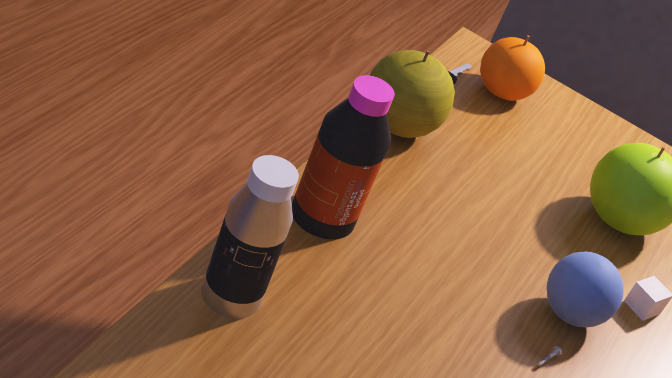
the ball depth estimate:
0.834 m
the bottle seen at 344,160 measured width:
0.05 m
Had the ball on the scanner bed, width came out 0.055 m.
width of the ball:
0.055 m
